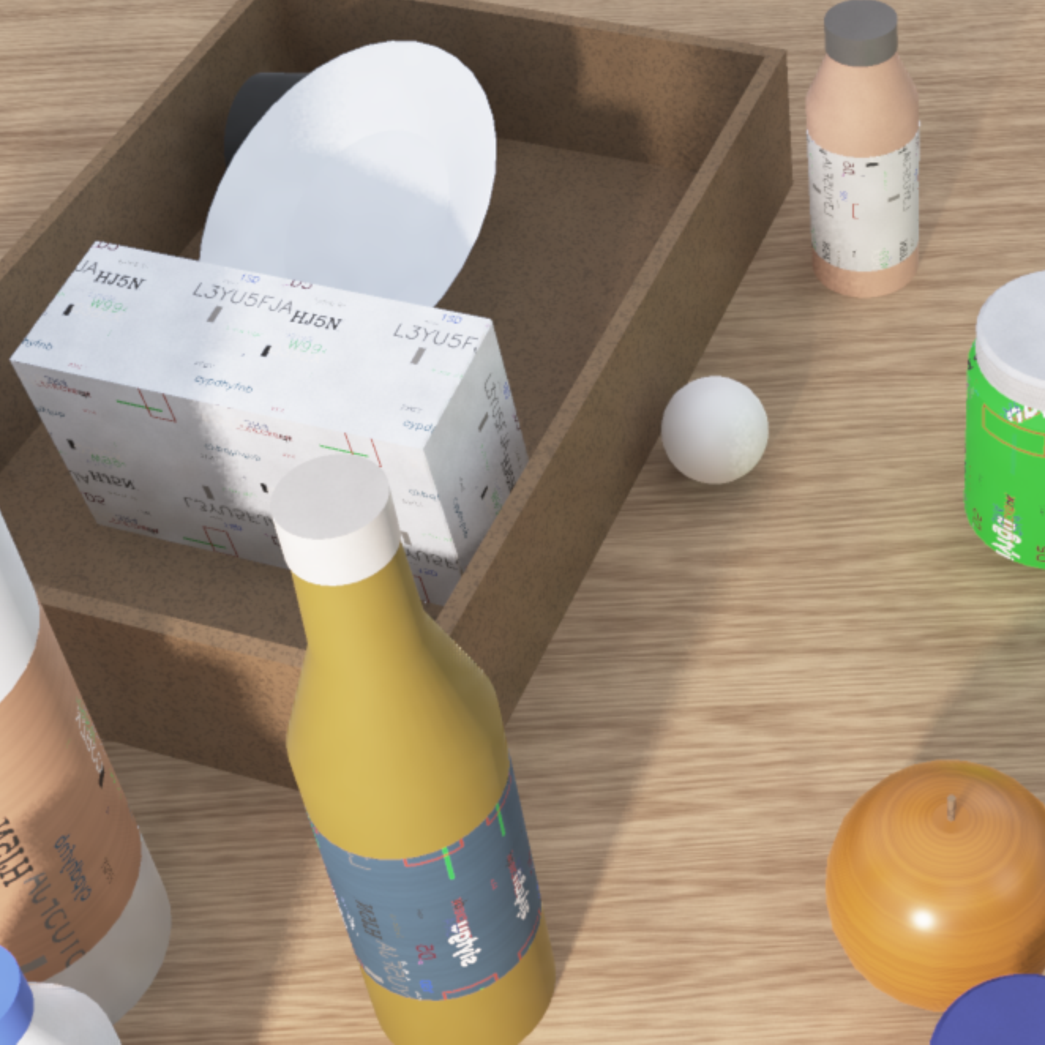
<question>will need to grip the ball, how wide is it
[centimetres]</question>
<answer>4.2 cm.</answer>
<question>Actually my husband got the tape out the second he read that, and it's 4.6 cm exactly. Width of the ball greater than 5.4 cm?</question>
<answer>No.</answer>
